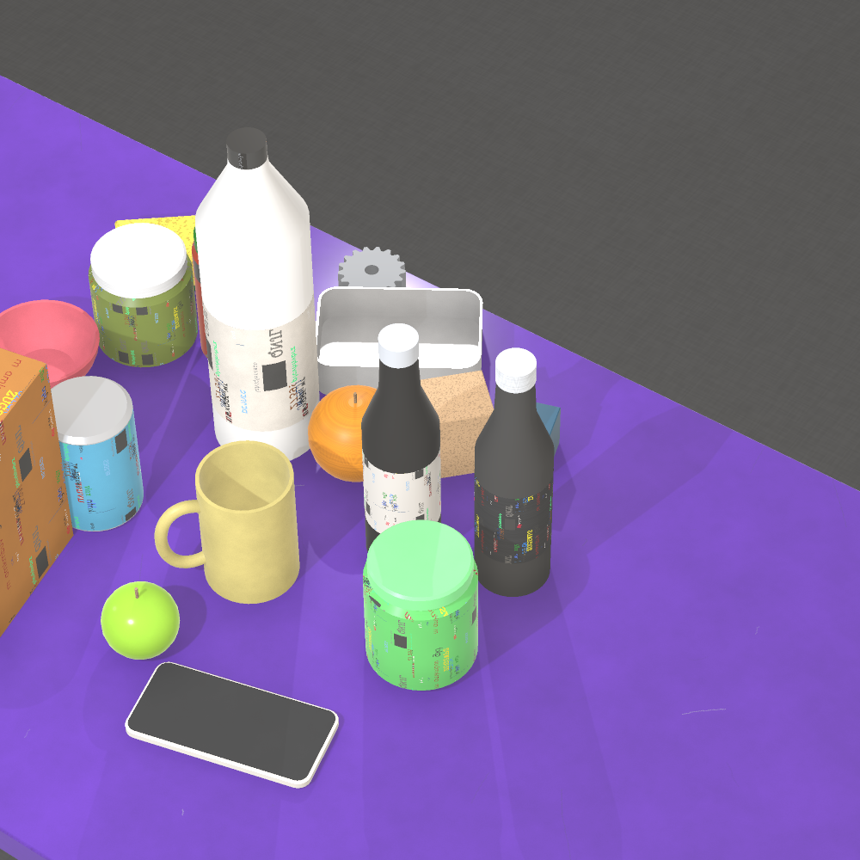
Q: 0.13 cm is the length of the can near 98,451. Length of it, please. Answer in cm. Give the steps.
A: 0.13 cm can't be right, so I'll go by the picture.
Distance from the camera: about 222.6 cm
Edge pixels: (88, 376), (112, 528)
Apparent span = sqrt((112 - 88)^2 + (528 - 376)^2) = 154 px
Focal length: about 2810 px
Real span = distance from the camera * apparent span / focal length = 222.6 * 154 / 2810 = 12.2 cm
